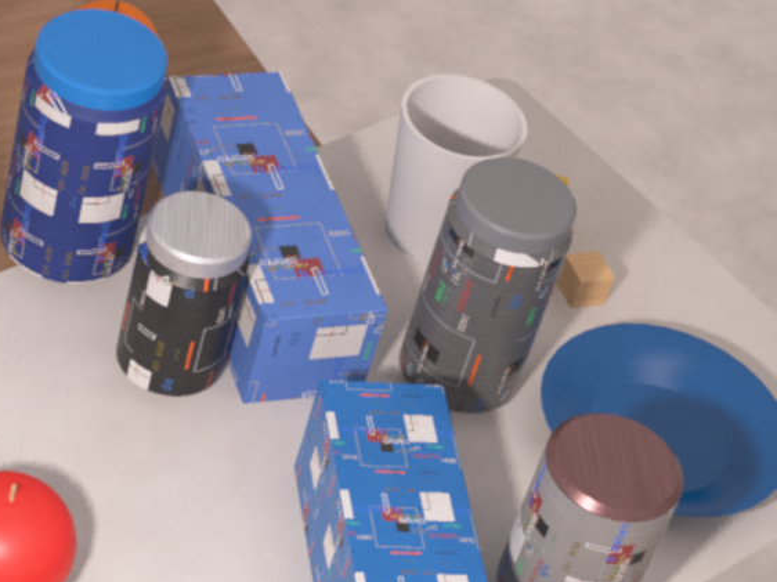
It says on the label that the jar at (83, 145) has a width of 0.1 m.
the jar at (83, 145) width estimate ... 0.1 m
